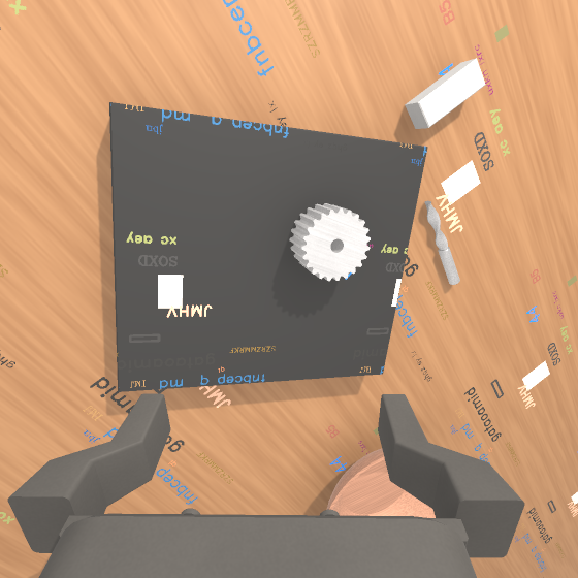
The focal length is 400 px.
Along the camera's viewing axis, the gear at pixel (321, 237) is 21cm out.
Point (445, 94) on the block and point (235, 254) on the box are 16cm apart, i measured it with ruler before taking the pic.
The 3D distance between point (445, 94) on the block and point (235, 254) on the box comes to 16cm.
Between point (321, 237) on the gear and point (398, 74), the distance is 12cm.
